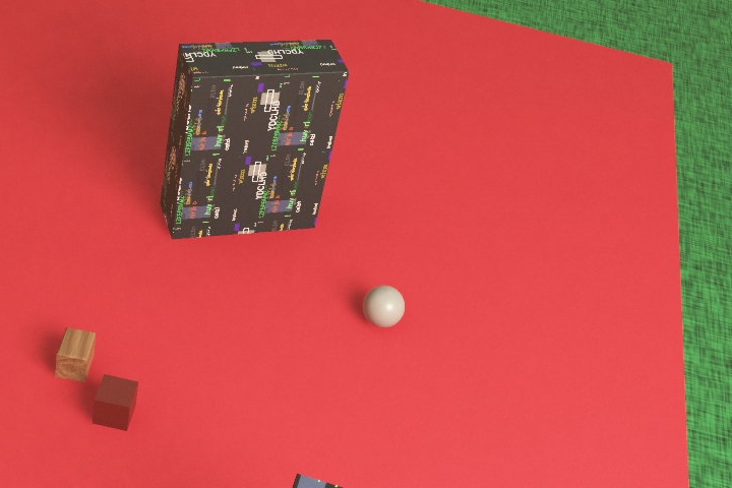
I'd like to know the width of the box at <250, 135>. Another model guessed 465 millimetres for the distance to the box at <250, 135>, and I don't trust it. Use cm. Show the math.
Distance from the camera ~ 134.8 cm
Edges: (168, 129), (332, 148)
Size in pixels = sqrt((332 - 168)**2 + (148 - 129)**2) = 165 px
Focal length ~ 1310 px
True size = distance from the camera * size in pixels / focal length = 134.8 * 165 / 1310 = 17.0 cm
